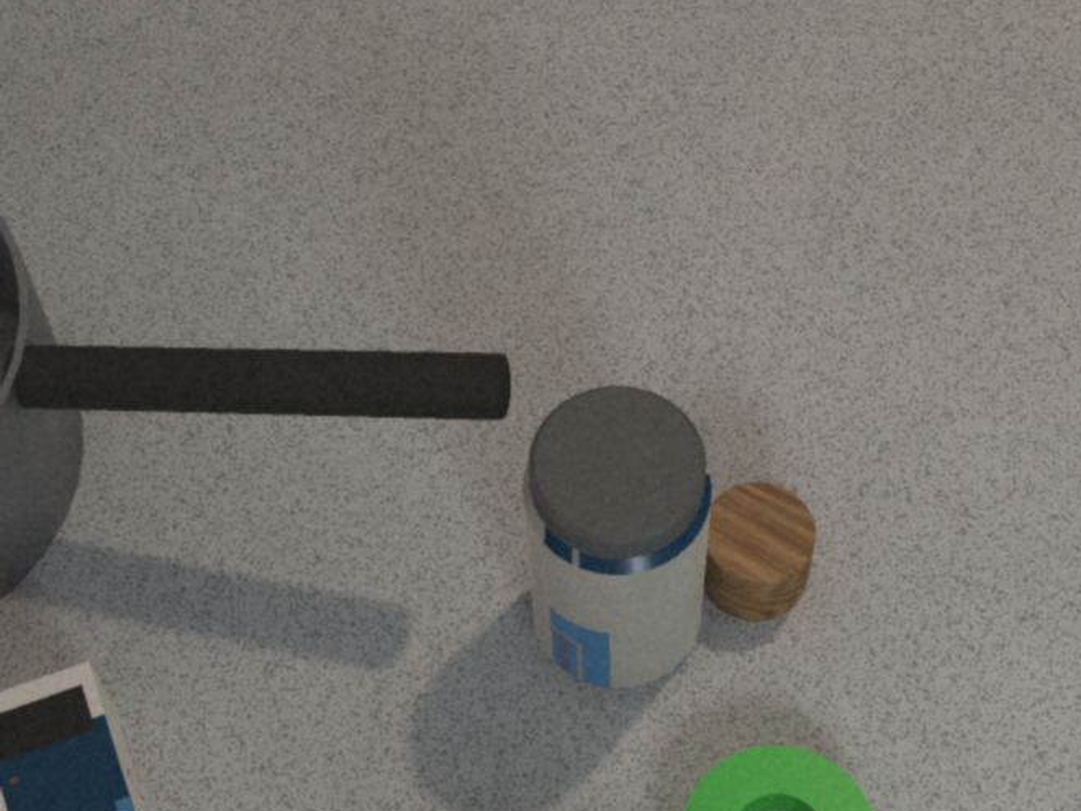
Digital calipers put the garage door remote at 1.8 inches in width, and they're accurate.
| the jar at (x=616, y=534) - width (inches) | 2.3 |
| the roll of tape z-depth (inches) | 29.1 |
